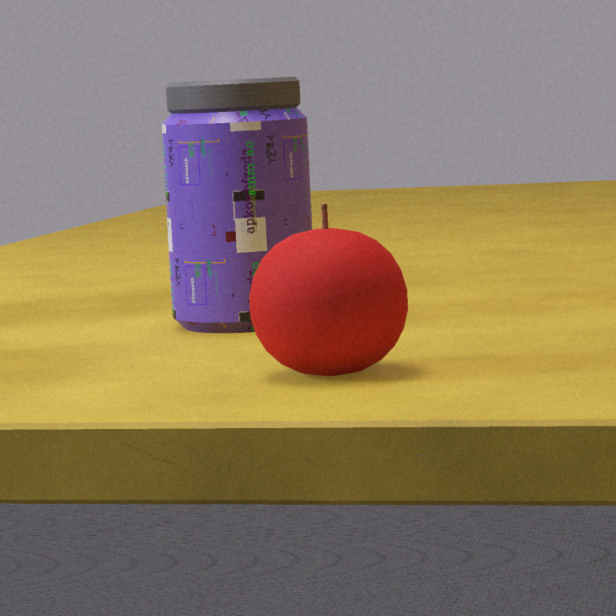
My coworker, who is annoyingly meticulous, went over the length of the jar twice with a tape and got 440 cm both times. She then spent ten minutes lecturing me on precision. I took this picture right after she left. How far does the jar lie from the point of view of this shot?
Its depth is about 95.1 cm.
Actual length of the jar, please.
It looks closer to 12 cm, so I'd double-check that 440 cm.
